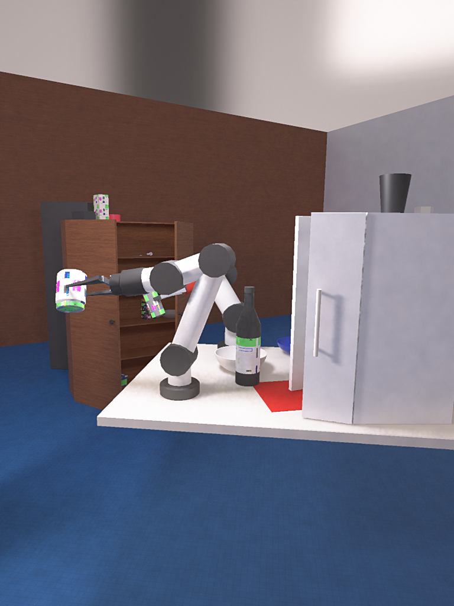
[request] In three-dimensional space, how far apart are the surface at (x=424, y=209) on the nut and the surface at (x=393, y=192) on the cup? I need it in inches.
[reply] about 3.9 in
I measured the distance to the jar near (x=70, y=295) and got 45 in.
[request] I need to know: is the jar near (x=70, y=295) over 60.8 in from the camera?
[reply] no
